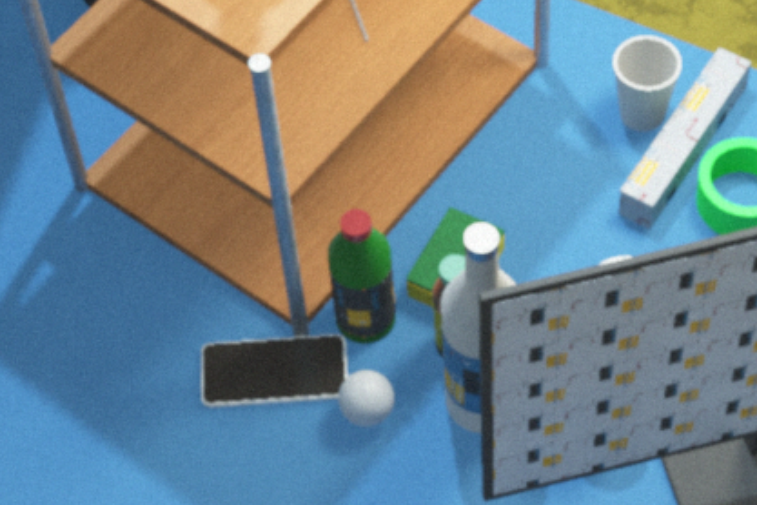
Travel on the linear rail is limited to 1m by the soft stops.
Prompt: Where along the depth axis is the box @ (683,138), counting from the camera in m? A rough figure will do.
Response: 2.2

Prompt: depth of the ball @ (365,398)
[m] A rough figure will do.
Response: 2

